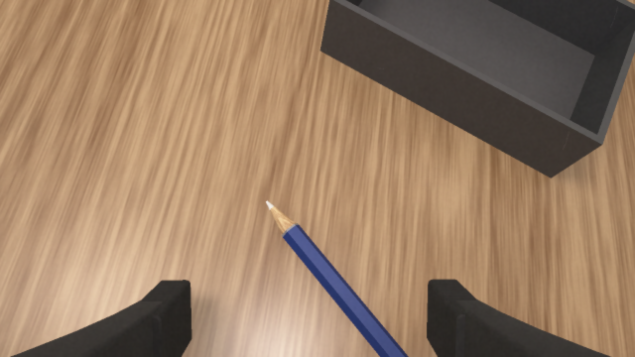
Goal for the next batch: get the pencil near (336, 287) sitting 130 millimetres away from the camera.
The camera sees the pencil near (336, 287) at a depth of 159 millimetres.
